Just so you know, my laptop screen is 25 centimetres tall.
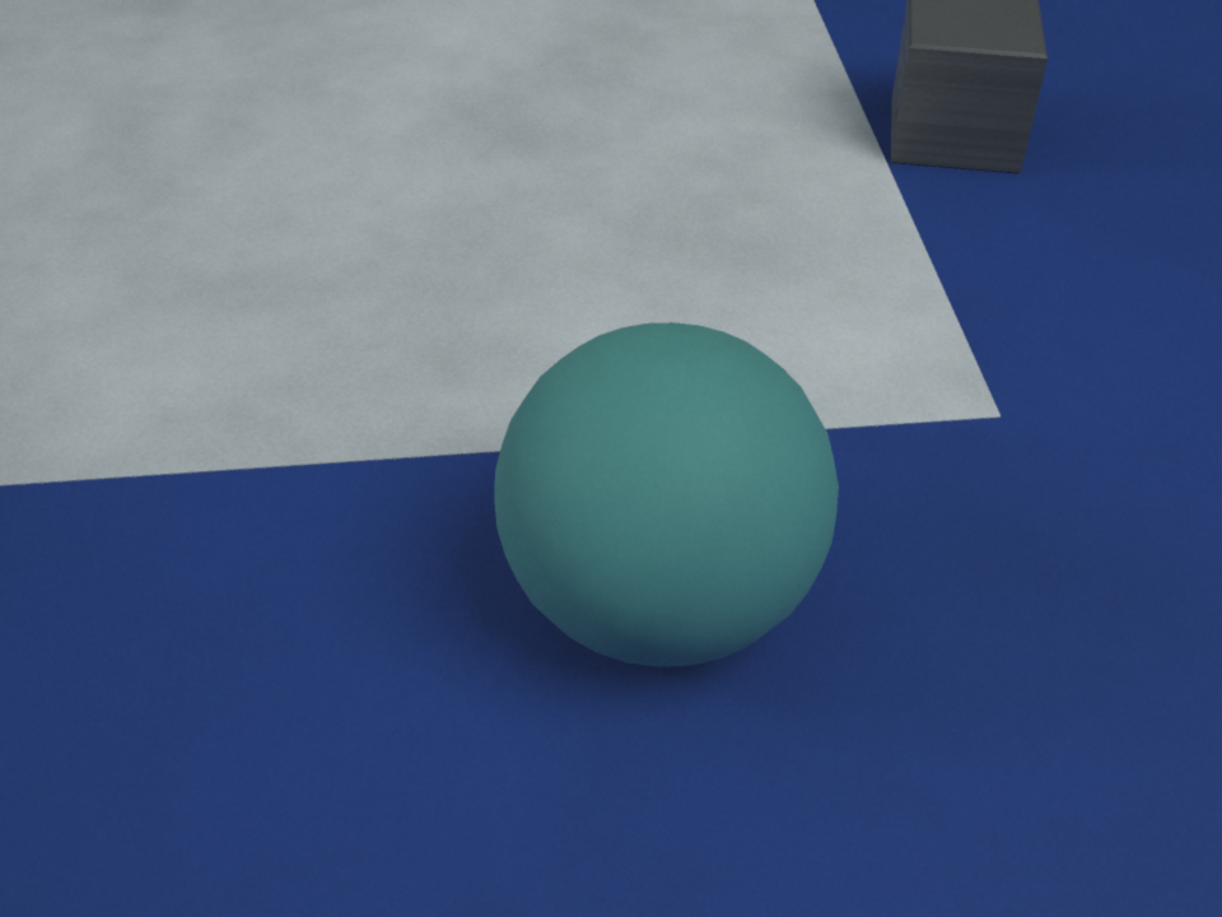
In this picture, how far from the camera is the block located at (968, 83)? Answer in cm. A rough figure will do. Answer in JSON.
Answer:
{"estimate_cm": 33}
